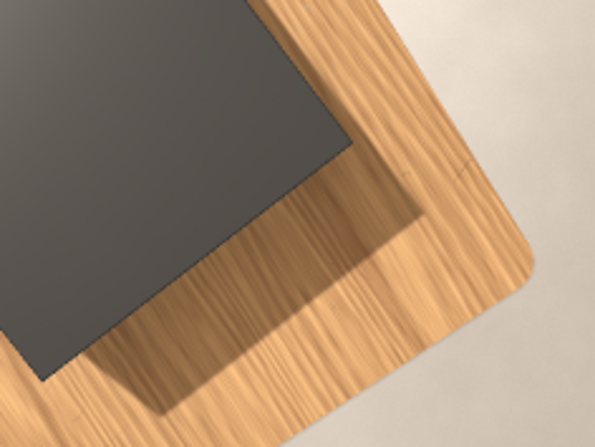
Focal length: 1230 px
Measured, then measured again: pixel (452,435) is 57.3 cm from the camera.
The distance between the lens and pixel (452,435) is 57.3 cm.
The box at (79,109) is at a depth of 44.8 cm.
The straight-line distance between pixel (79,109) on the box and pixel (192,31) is 5 cm.
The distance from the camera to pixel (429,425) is 57.2 cm.
